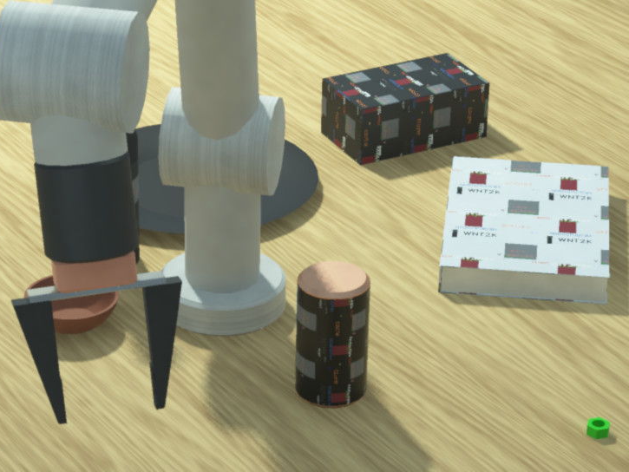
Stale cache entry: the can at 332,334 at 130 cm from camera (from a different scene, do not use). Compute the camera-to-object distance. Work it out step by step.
Physical size ≈ 13.4 cm
Opposite edges: (331, 408), (334, 261)
Apparent size = √((334 - 331)² + (408 - 261)²) = 147 px
Focal length ≈ 2390 px
Distance = focal length · physical size / apparent size = 2390 · 13.4 / 147 = 217.9 cm
